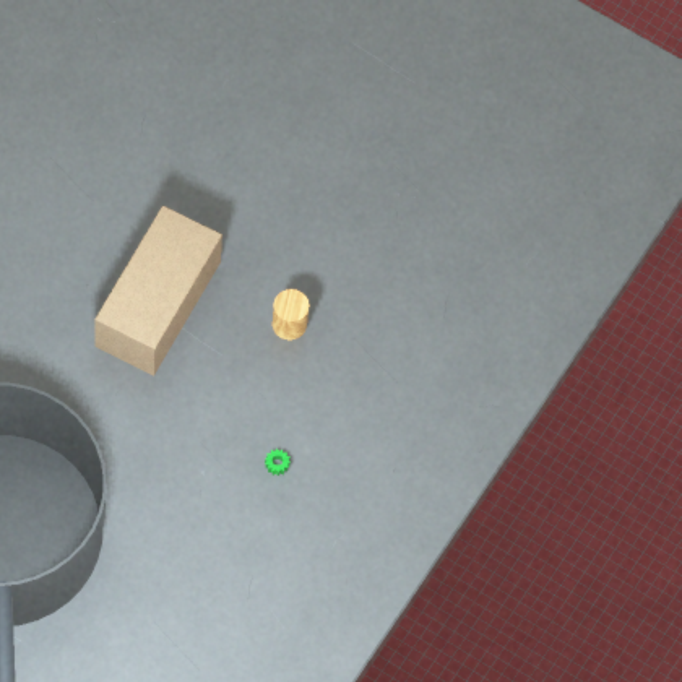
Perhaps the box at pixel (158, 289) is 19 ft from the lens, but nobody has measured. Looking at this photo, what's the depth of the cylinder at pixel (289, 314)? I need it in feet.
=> 14.4 ft
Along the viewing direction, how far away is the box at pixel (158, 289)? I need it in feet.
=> 14.4 ft
